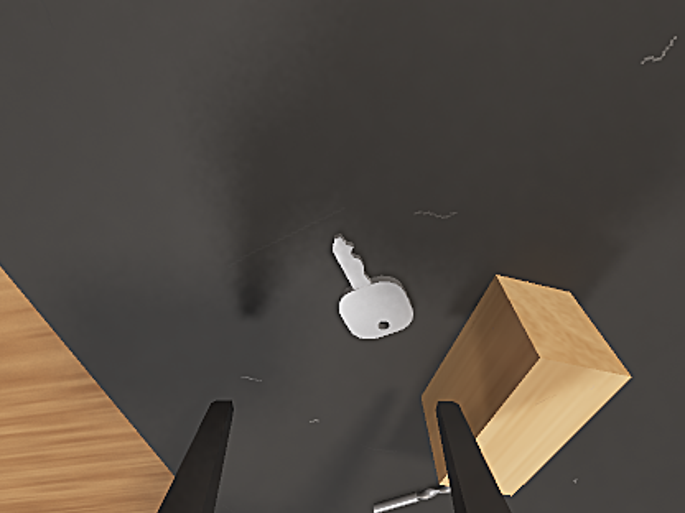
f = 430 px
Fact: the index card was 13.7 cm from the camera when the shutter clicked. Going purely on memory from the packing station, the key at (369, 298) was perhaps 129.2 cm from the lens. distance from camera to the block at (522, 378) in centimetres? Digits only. 11.4
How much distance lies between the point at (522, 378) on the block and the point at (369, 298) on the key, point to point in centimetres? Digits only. 5
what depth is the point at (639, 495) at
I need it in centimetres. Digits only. 21.7
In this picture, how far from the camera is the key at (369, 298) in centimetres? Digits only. 14
